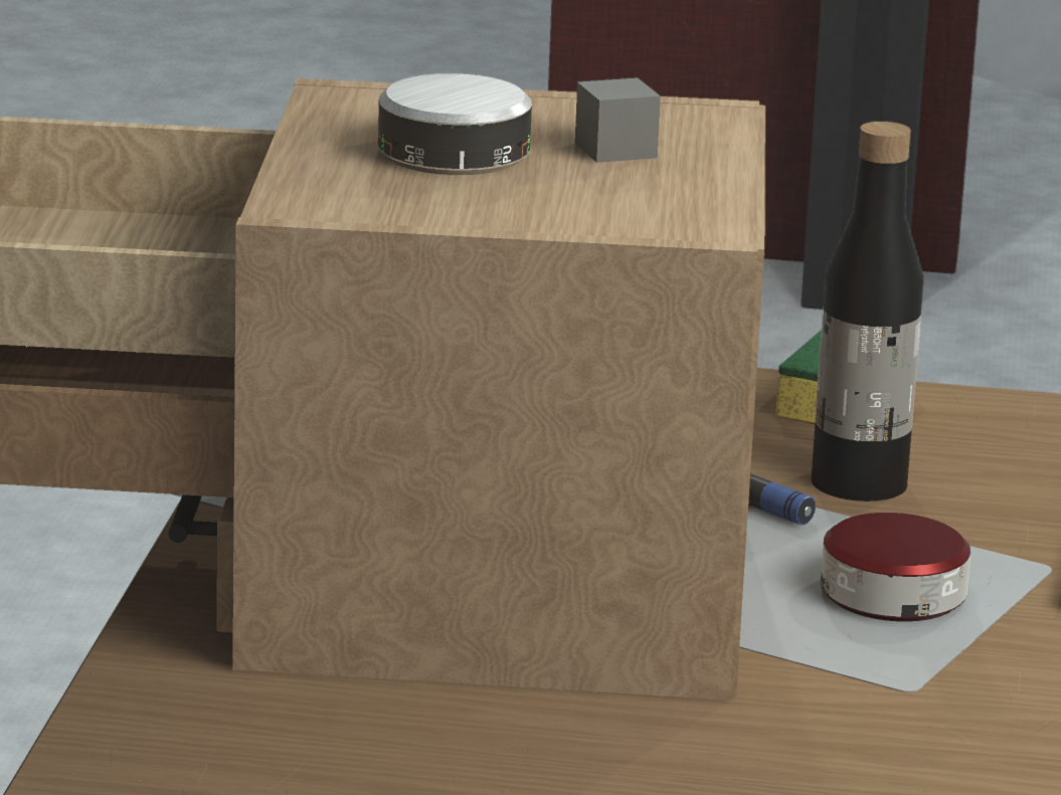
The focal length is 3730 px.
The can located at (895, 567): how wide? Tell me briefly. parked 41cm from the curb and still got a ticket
For the can located at (895, 567), the width is 8cm.
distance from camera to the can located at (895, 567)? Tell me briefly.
The distance from the camera to the can located at (895, 567) is 212cm.
